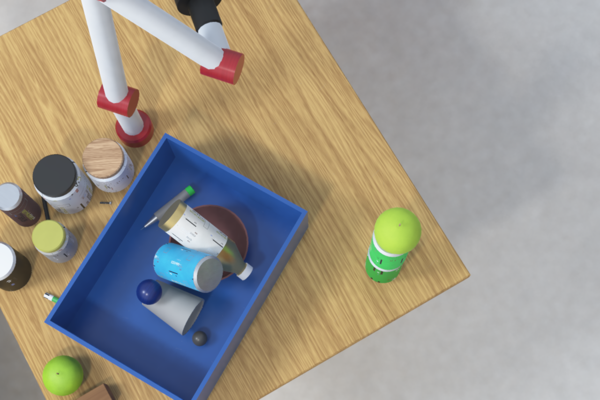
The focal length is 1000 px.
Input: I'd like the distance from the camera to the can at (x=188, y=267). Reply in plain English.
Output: In camera coordinates, the can at (x=188, y=267) has a depth of 172 cm.
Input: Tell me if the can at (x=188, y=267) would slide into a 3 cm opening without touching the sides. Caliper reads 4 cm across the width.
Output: Nope
